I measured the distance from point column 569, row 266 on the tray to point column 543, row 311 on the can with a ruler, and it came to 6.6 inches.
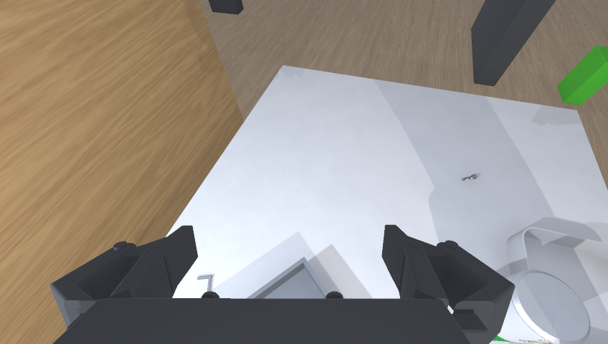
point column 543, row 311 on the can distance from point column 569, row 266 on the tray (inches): 6.6
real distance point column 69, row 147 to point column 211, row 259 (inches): 11.1
